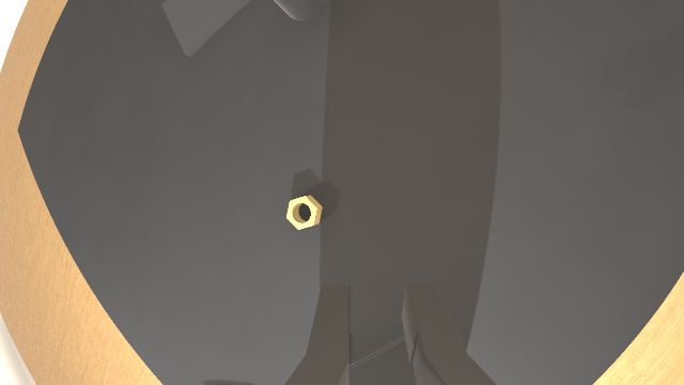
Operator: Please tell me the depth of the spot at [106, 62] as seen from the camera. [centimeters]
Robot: The camera is separated from the spot at [106, 62] by 28 cm.
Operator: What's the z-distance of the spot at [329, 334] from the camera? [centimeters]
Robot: The spot at [329, 334] is at a depth of 8.2 cm.
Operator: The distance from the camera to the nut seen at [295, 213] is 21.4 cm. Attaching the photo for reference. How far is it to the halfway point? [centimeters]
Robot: That would be 10.7 cm.
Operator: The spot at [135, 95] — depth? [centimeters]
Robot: The camera sees the spot at [135, 95] at a depth of 26.4 cm.
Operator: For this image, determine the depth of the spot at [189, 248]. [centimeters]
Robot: In camera coordinates, the spot at [189, 248] has a depth of 24.8 cm.
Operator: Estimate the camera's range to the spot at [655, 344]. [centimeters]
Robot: The distance from the camera to the spot at [655, 344] is 79.8 cm.
